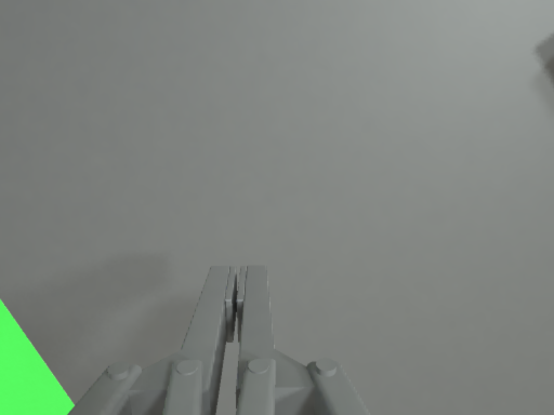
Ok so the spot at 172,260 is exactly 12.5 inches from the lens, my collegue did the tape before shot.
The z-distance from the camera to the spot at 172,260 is 12.5 inches.
